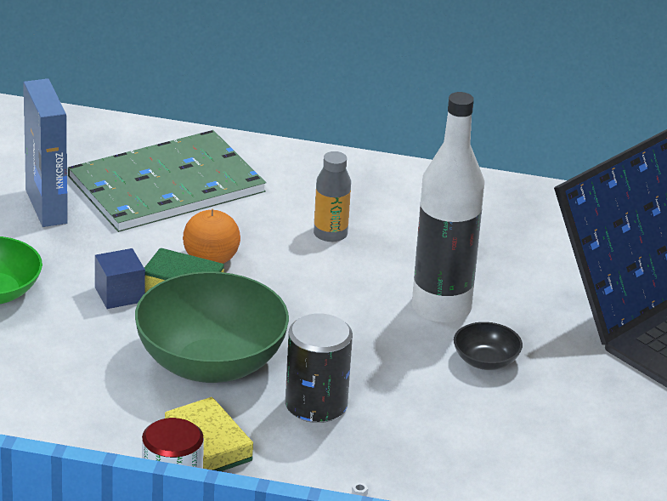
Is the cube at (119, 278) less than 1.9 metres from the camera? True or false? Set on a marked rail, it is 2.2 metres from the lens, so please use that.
false
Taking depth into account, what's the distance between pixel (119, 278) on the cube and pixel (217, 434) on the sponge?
~0.23 metres
